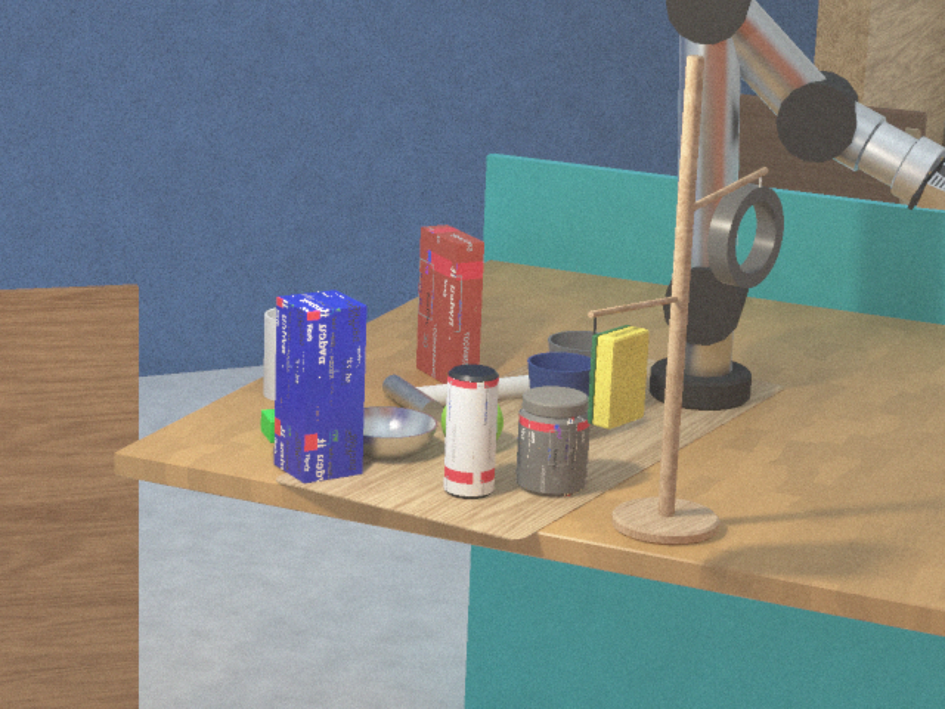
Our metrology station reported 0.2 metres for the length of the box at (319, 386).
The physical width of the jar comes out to 0.07 metres.
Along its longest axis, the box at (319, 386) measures 0.2 metres.
